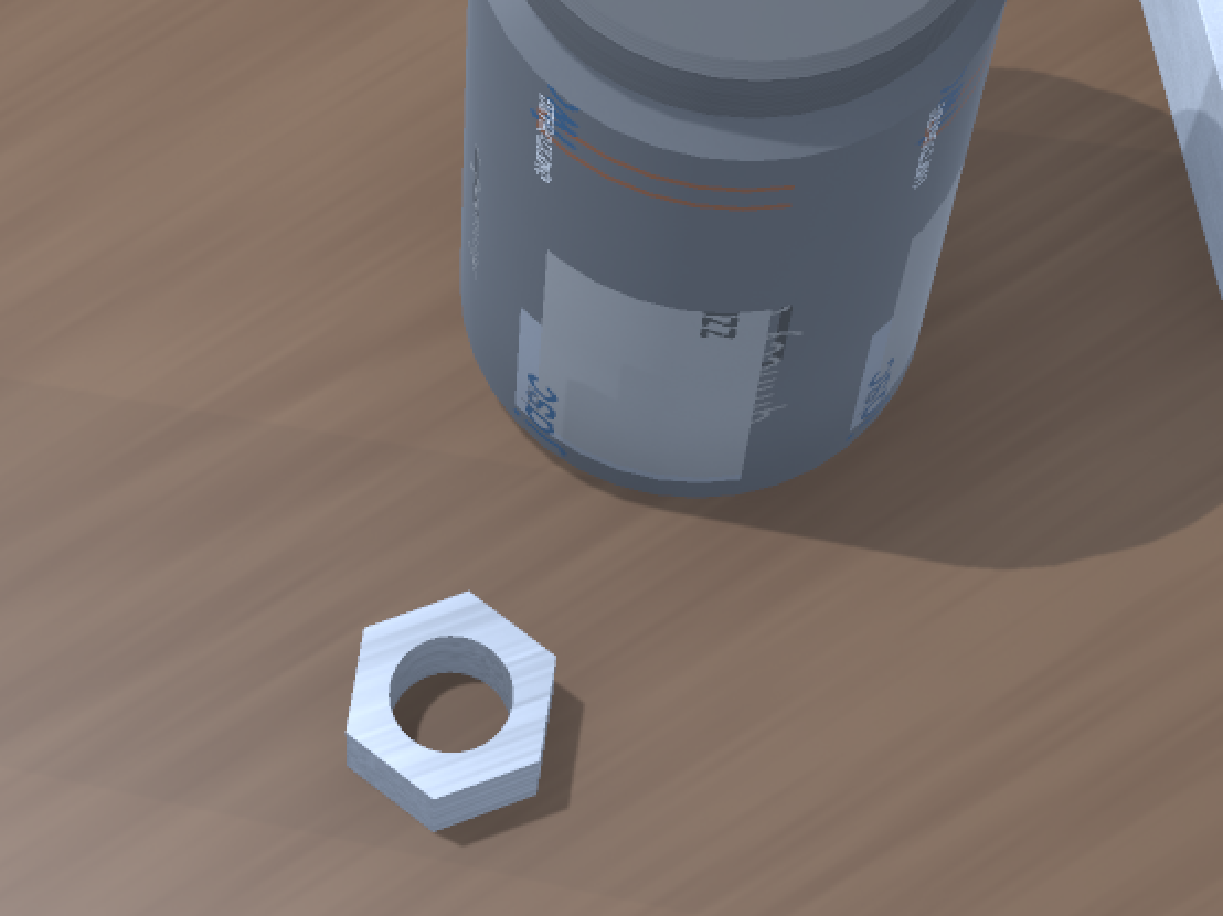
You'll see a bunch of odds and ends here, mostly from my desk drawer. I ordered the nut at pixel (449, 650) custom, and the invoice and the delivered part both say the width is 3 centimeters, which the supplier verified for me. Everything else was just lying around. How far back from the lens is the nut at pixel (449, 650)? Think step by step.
True size ≈ 3.0 cm (your figure)
Opposite edges: (354, 696), (545, 726)
Apparent size = √((545 - 354)² + (726 - 696)²) = 193 px
Focal length ≈ 4350 px
Distance = focal length · true size / apparent size = 4350 · 3.0 / 193 = 67.6 cm
